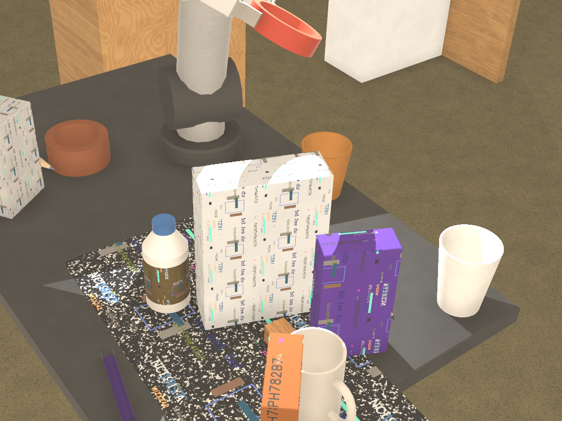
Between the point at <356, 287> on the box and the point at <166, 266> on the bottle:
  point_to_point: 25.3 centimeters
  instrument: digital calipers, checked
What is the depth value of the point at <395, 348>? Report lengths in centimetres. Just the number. 108.9
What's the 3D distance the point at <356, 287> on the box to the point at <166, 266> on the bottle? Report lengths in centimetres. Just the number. 25.3
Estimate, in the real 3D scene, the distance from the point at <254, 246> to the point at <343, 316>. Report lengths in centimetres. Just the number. 14.1
